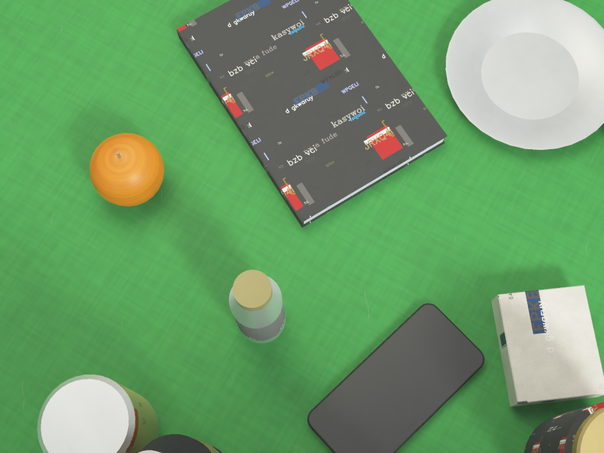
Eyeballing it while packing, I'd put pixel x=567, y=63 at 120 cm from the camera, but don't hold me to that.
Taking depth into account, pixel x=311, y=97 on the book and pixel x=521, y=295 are 27 cm apart.
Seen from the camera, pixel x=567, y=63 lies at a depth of 82.7 cm.
